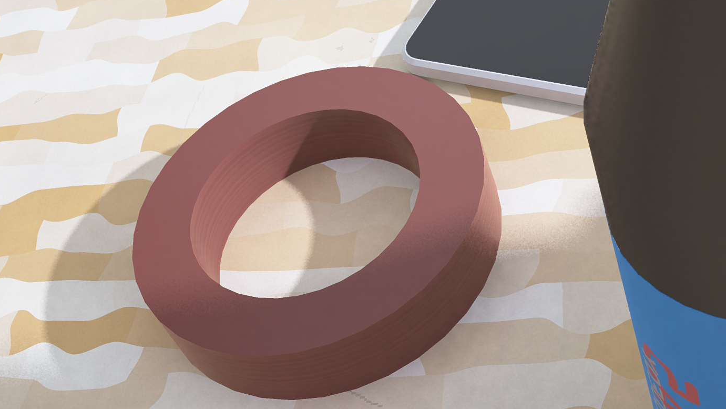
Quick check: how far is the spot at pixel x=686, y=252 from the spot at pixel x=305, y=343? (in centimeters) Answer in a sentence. I'd say 16.6 cm.
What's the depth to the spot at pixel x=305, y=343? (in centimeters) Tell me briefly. Depth: 33.2 cm.
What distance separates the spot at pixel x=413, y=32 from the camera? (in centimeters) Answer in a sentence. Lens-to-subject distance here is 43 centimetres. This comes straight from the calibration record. That's 43 cm.
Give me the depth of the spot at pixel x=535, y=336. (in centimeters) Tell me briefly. Depth: 34 cm.
